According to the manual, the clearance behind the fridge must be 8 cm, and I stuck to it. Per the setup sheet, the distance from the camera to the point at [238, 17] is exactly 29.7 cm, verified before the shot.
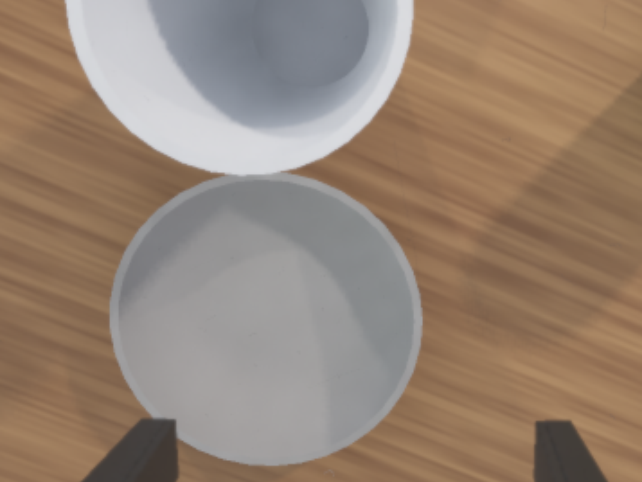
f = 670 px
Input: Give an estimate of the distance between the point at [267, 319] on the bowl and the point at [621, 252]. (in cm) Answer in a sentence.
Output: I get 18.5 cm.
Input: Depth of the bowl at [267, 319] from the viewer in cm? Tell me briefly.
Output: 35.5 cm.
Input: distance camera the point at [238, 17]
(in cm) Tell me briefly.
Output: 29.7 cm, as you mentioned.
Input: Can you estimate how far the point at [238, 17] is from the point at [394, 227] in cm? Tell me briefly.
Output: 12.6 cm
